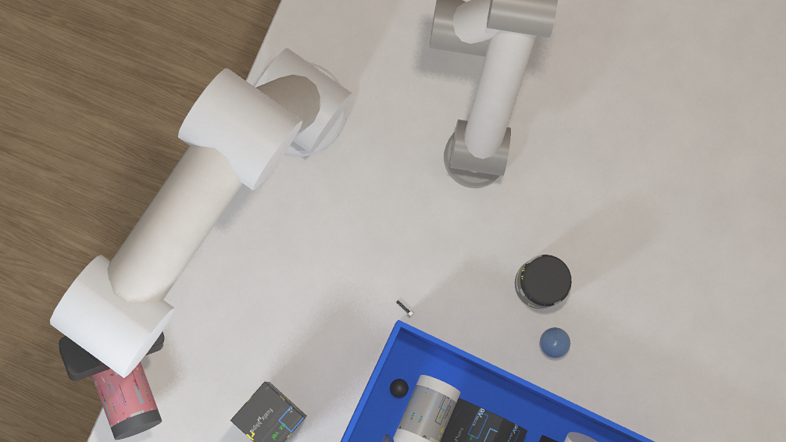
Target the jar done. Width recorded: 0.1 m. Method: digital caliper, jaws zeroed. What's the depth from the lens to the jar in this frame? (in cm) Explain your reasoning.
Real span = 10.0 cm (your figure)
Opposite edges: (515, 290), (570, 272)
Apparent span = sqrt((570 - 515)^2 + (290 - 272)^2) = 58 px
Focal length: about 1760 px
Depth = focal length * real span / apparent span = 1760 * 10.0 / 58 = 303.4 cm
